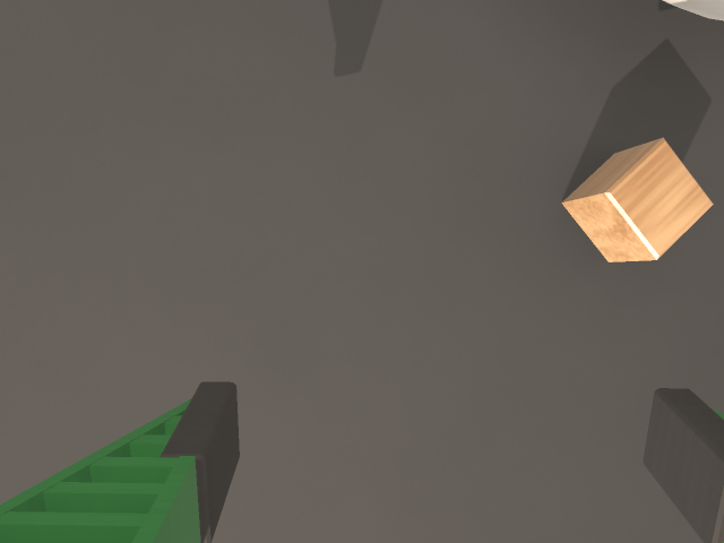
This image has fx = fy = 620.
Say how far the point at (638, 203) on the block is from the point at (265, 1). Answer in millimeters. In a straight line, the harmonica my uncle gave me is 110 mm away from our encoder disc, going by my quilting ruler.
around 120 mm
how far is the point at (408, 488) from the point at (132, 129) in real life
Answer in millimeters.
around 129 mm
